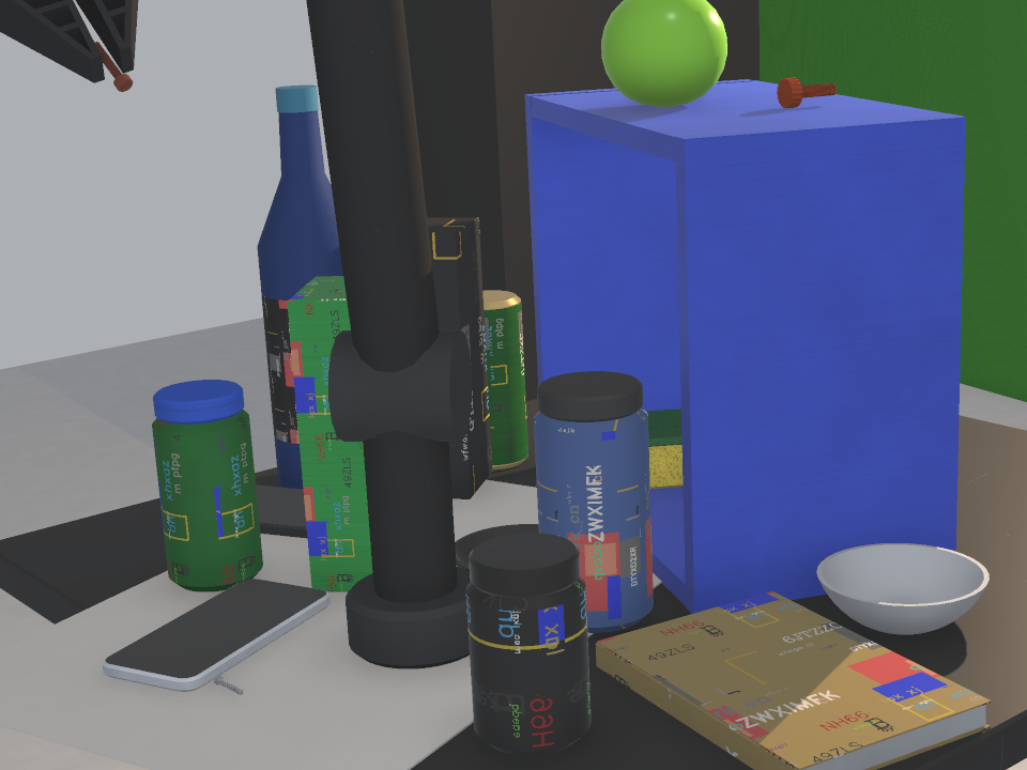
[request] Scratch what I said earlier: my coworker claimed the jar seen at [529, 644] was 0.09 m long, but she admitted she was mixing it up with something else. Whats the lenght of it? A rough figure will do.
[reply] 0.11 m.
